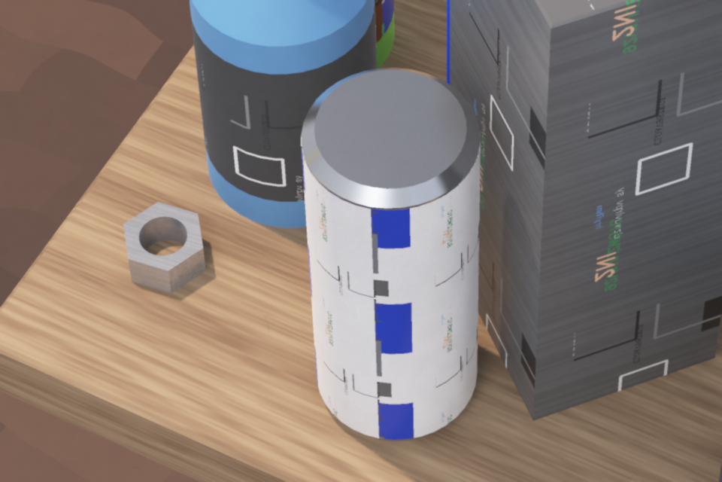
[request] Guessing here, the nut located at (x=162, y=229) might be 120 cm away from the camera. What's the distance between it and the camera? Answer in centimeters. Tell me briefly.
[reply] The depth is 97.3 centimeters.
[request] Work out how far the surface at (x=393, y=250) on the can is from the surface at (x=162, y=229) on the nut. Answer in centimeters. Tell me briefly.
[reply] Estimated: 15.6 centimeters.
